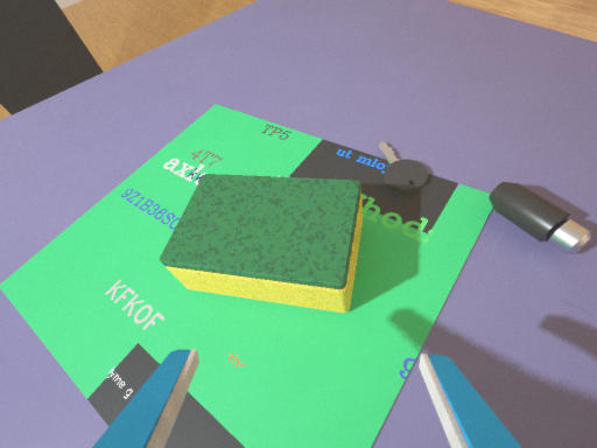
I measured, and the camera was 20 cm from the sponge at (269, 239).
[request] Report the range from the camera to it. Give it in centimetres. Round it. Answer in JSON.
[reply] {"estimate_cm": 20}
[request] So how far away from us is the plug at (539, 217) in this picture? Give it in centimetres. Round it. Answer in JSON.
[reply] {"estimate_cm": 20}
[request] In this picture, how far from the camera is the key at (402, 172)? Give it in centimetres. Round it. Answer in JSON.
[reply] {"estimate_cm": 26}
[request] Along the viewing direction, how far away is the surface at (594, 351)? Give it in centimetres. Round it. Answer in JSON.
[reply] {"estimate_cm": 17}
